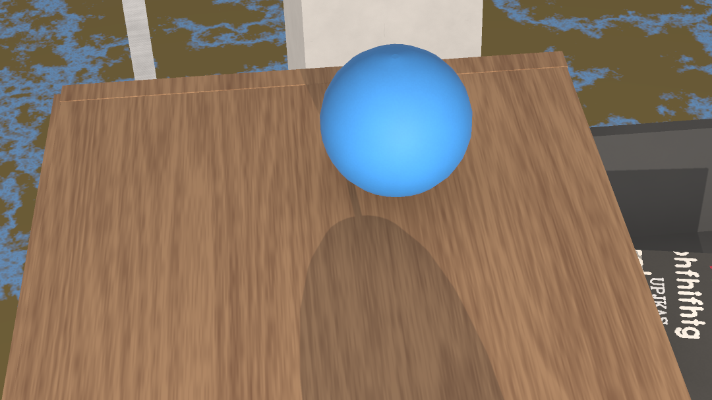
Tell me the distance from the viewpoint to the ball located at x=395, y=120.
The ball located at x=395, y=120 is at a depth of 540mm.
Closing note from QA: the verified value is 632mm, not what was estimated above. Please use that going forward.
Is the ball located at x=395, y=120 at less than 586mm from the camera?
no
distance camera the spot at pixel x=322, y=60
Measured from the camera, the spot at pixel x=322, y=60 is 2225mm away.
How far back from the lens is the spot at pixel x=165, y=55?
The scene depth at the spot at pixel x=165, y=55 is 3137mm.
